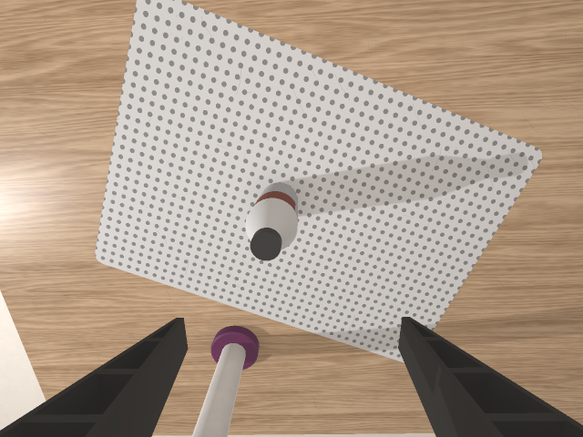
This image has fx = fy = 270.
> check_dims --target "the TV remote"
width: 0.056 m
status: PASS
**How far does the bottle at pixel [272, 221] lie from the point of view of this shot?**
0.283 m

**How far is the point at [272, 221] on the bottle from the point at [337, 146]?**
0.195 m

